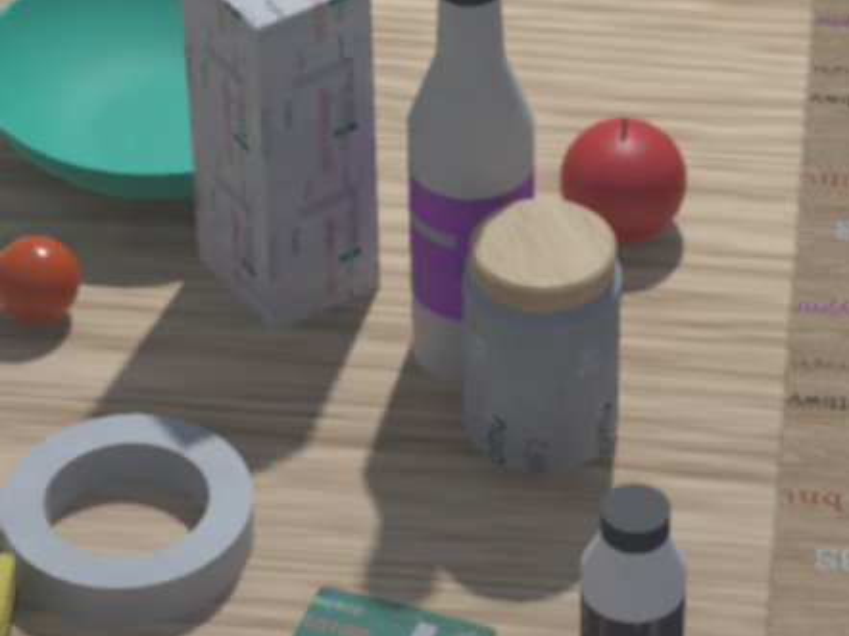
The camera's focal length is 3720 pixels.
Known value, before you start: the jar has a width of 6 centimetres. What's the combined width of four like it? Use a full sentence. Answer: It works out to 24 centimetres.
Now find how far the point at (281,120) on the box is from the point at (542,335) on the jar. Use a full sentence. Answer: In the real scene, the point at (542,335) on the jar and the point at (281,120) on the box are separated by 14 centimetres, point to point.
